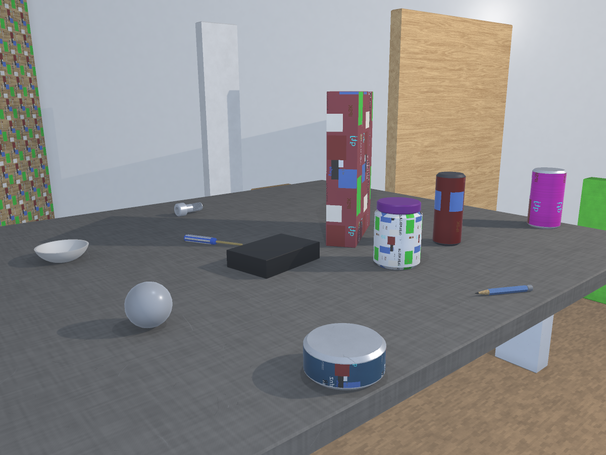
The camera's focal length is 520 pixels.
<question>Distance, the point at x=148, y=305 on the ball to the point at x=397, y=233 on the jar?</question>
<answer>404 millimeters</answer>
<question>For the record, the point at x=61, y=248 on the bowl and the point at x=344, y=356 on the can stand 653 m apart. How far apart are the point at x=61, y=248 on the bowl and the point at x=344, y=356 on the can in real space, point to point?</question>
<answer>Roughly 653 millimeters. The 653 m figure must have the wrong number or unit.</answer>
